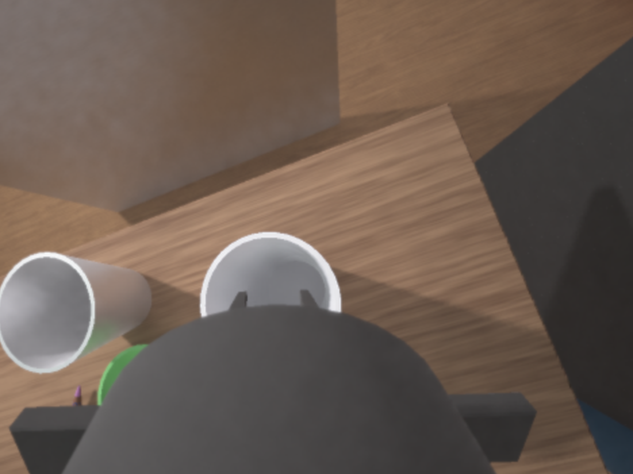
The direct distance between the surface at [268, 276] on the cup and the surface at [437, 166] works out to 17.4 cm.
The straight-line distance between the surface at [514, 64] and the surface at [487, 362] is 112.8 cm.
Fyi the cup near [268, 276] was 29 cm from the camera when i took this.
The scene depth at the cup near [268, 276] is 29 cm.
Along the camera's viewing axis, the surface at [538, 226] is 58.3 cm out.
